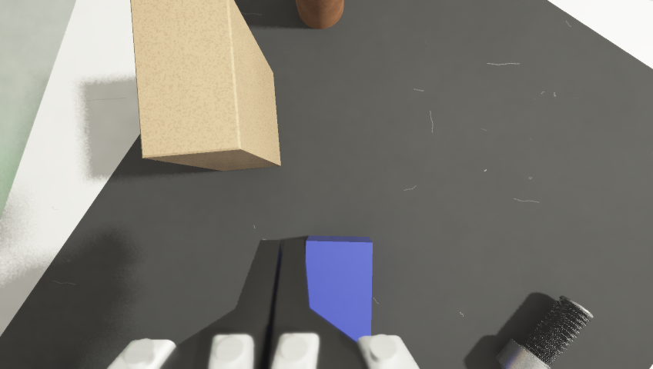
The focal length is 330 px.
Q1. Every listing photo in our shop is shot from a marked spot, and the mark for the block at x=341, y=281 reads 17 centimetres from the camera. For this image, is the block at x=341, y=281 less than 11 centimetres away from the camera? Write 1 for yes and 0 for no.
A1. 0

